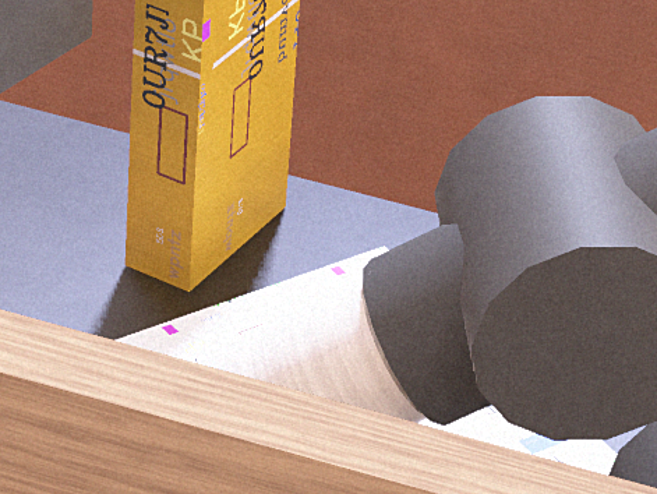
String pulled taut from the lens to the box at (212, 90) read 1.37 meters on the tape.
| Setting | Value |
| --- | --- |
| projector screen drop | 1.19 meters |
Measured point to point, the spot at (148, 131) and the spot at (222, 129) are 0.03 meters apart.
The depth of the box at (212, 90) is 1.37 meters.
